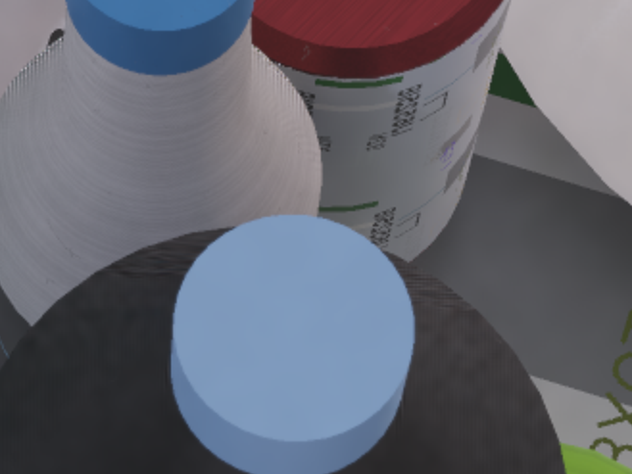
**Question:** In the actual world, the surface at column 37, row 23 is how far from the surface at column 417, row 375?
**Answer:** 336 mm

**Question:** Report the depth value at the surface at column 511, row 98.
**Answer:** 822 mm

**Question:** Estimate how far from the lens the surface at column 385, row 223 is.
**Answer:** 769 mm

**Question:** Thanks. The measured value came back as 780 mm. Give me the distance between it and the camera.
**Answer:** 780 mm

